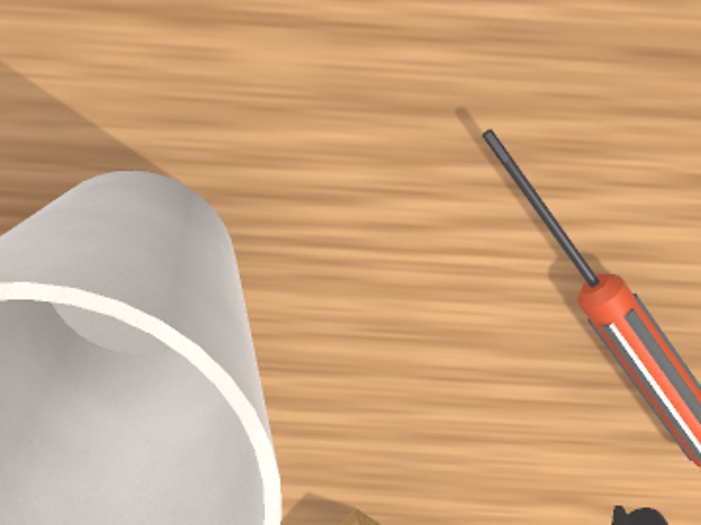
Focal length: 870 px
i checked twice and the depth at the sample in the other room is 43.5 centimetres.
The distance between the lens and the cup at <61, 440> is 21.9 centimetres.
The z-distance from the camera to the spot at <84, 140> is 24 centimetres.
